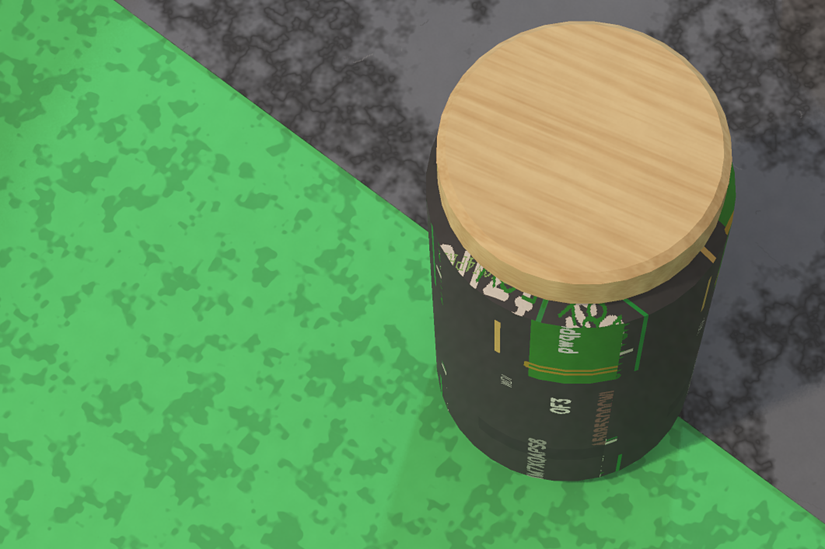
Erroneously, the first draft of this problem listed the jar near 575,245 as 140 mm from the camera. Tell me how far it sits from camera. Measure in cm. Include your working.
Physical span ≈ 6.9 cm
Endpoints: (429, 251), (724, 251)
Apparent span = 724 - 429 = 295 px
Focal length ≈ 2050 px
Depth = focal length * physical span / apparent span = 2050 * 6.9 / 295 = 47.9 cm
